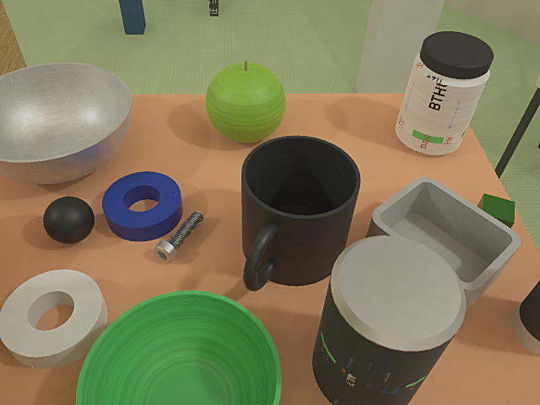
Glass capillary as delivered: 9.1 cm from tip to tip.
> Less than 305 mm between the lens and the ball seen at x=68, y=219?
No
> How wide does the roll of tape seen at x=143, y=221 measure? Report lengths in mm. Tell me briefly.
The roll of tape seen at x=143, y=221: about 65 mm.
